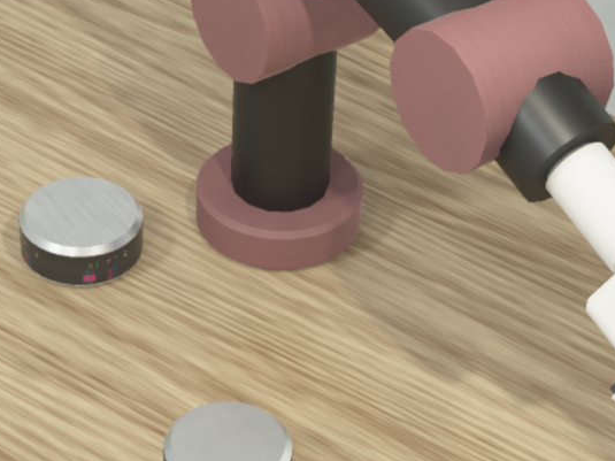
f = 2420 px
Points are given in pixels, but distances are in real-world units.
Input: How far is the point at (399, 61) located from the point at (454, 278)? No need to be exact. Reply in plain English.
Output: I'd say 0.3 m.
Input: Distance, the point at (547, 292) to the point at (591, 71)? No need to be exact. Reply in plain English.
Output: Somewhere around 0.3 m.
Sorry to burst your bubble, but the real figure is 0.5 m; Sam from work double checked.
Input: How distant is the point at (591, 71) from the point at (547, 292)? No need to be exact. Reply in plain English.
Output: 0.5 m, as you mentioned.
